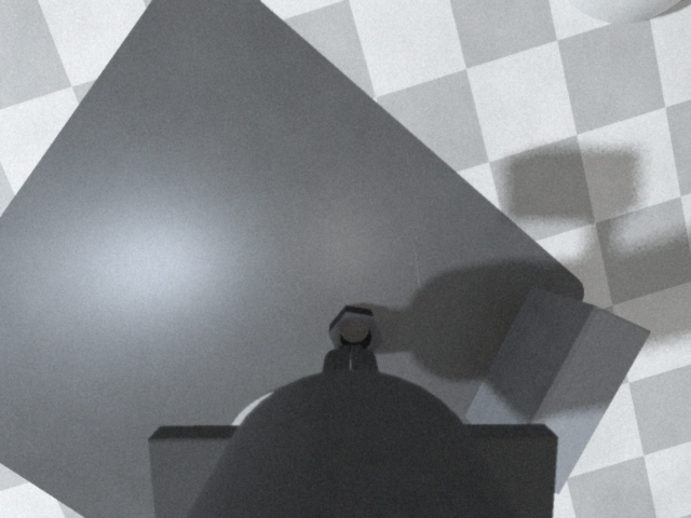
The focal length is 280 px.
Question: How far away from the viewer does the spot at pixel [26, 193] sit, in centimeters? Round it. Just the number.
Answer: 15

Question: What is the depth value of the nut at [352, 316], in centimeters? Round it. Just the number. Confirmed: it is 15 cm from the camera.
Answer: 15

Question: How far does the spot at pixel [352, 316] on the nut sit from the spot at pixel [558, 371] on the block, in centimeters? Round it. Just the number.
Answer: 10

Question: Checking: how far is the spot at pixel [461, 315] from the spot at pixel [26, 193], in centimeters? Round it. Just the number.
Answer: 26

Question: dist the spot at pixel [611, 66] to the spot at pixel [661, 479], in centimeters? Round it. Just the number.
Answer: 26

